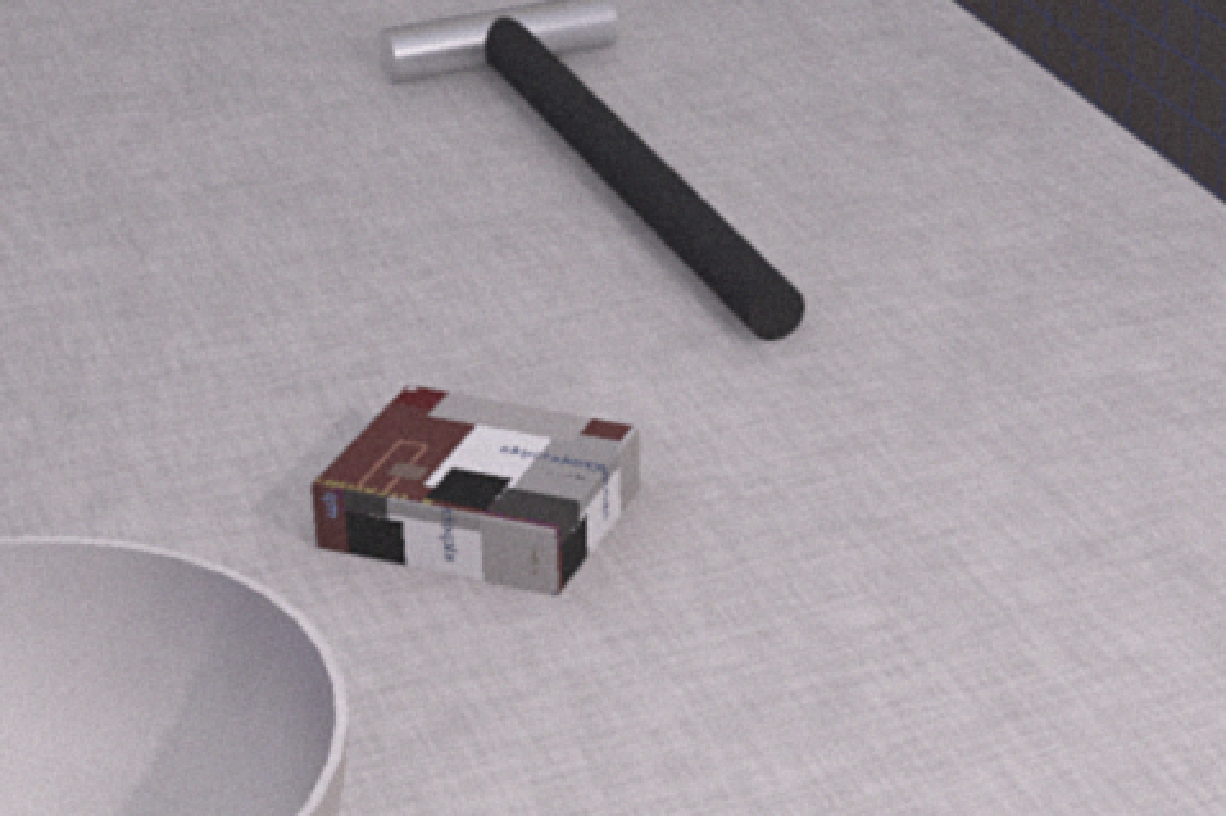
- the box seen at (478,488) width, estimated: 0.098 metres
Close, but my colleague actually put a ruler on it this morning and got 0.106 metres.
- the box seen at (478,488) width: 0.106 metres
